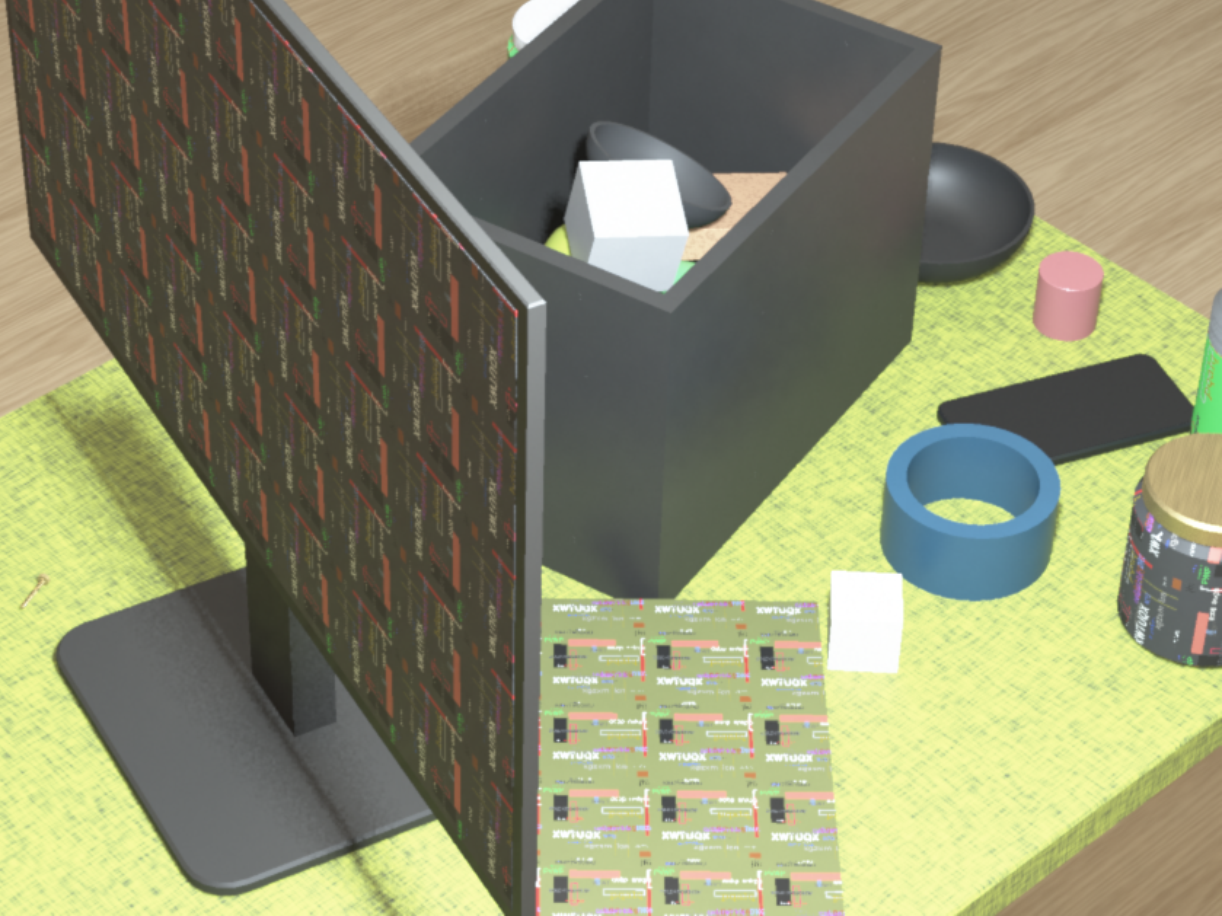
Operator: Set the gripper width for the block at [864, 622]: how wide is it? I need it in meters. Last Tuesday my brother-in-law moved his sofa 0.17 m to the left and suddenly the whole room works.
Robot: Roughly 0.04 m.
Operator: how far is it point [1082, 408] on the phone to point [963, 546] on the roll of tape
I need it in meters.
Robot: Roughly 0.19 m.
